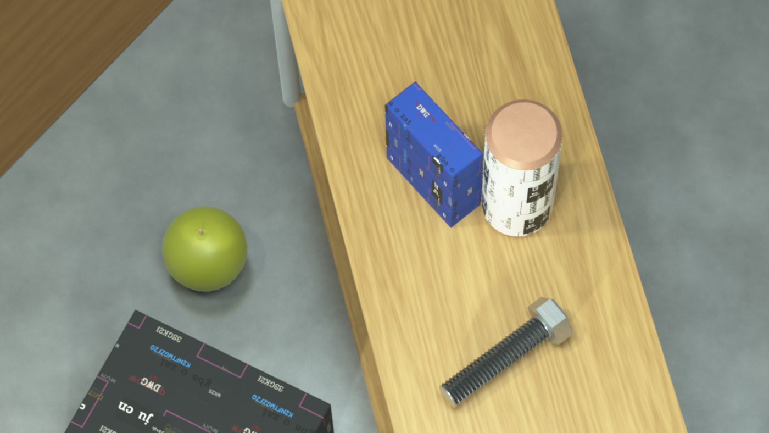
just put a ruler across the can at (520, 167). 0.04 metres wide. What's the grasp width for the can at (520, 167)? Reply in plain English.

It's 0.04 metres, as stated.

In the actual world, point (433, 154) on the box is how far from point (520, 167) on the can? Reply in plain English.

I get 0.06 metres.

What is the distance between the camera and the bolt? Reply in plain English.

That's 1.31 metres.

